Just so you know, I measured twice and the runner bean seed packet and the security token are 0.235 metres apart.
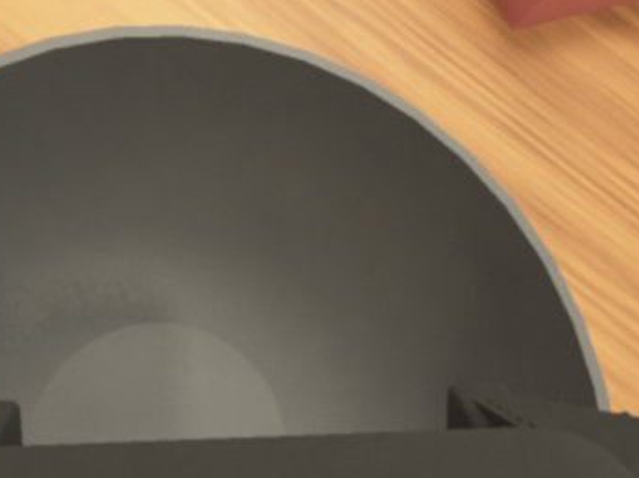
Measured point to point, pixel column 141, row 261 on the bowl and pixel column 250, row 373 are 0.044 metres apart.
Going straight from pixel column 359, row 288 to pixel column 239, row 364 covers 0.04 metres.
